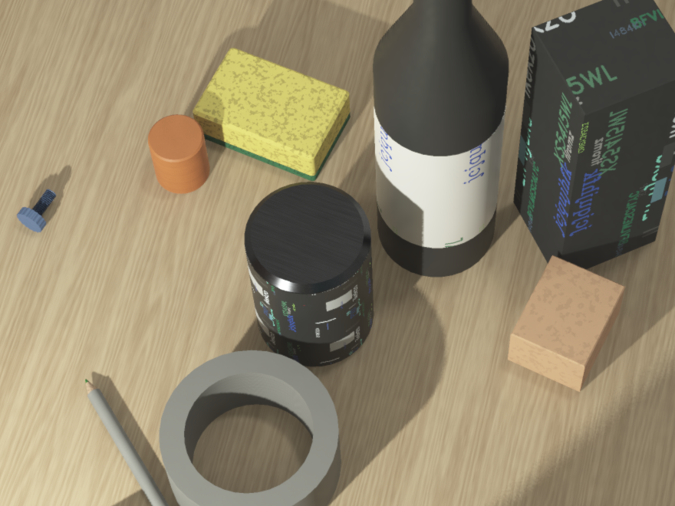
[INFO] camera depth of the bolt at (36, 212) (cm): 116.8
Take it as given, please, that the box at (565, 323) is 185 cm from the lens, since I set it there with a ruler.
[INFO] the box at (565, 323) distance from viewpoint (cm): 185
